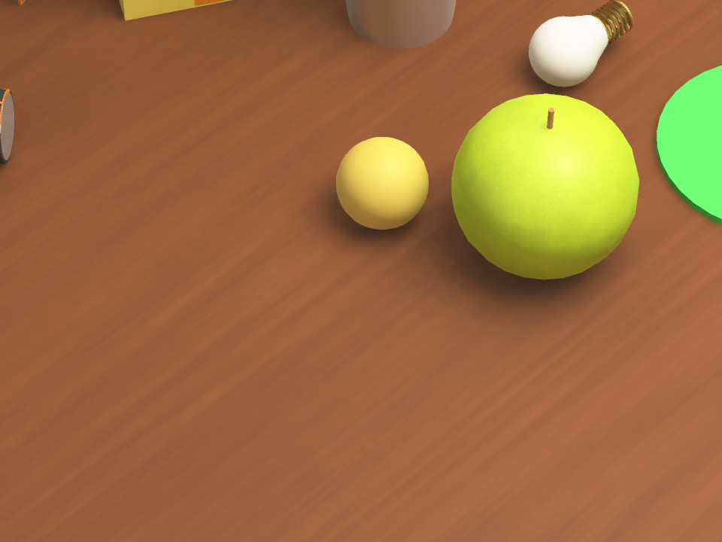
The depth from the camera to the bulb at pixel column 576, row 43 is 42 in.
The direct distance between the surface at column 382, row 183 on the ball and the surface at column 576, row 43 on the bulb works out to 5 in.
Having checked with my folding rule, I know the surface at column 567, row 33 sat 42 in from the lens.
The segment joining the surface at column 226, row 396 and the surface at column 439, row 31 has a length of 9 in.
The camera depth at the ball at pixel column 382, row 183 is 40 in.
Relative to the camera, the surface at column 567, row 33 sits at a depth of 42 in.
